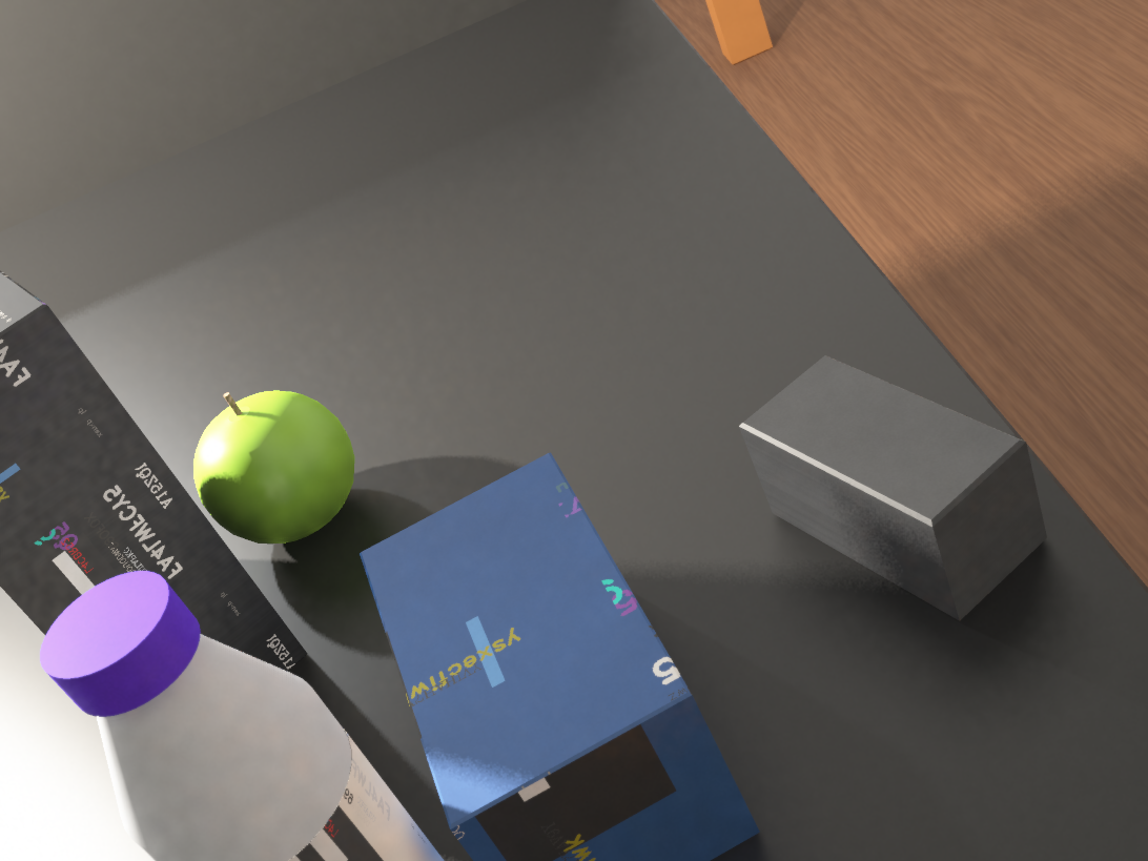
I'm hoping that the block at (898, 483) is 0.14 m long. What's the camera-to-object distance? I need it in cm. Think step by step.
Actual span ≈ 9.8 cm
Opposite edges: (768, 402), (1029, 552)
Span in the image = √((1029 − 768)² + (552 − 402)²) = 301 px
Focal length ≈ 1380 px
Distance = focal length × actual span ÷ span in the image = 1380 × 9.8 ÷ 301 = 44.9 cm
